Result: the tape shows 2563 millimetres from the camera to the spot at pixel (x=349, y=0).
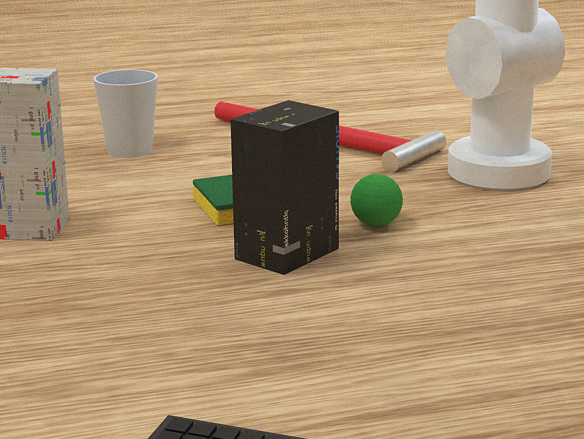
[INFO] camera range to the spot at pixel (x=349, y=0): 2563 millimetres
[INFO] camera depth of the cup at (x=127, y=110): 1550 millimetres
